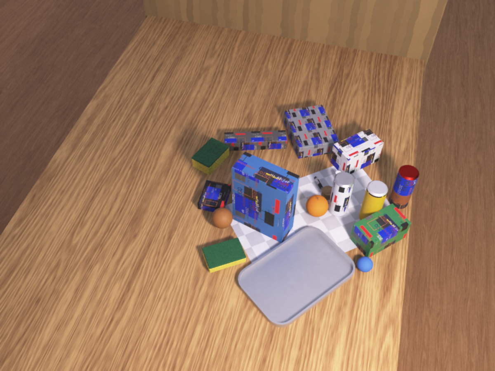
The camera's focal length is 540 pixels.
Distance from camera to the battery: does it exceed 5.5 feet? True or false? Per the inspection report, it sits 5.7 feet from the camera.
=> True
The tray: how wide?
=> 0.7 feet
